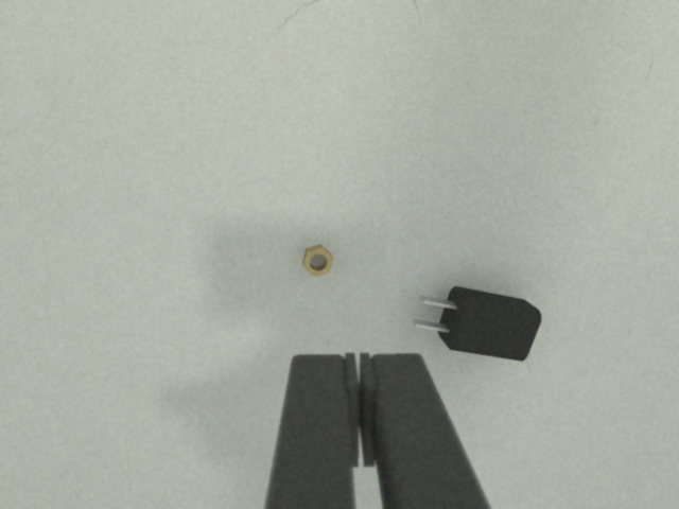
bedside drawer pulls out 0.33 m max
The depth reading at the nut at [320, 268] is 0.219 m.
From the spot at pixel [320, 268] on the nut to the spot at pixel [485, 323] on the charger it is 0.083 m.
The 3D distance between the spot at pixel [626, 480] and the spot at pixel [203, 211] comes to 0.313 m.
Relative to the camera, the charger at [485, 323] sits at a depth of 0.222 m.
